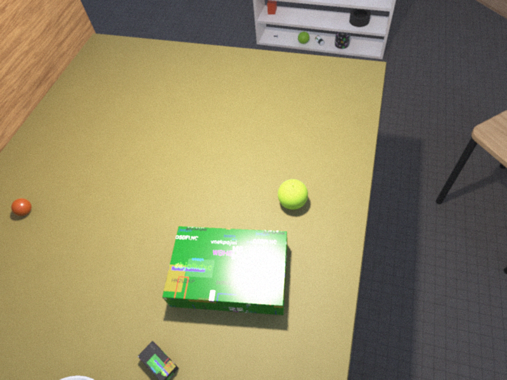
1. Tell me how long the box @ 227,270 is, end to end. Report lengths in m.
0.233 metres
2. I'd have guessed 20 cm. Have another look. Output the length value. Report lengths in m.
0.233 metres
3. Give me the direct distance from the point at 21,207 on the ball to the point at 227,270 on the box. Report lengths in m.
0.54 metres
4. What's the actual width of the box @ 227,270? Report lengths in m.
0.164 metres
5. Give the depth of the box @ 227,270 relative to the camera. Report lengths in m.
0.775 metres
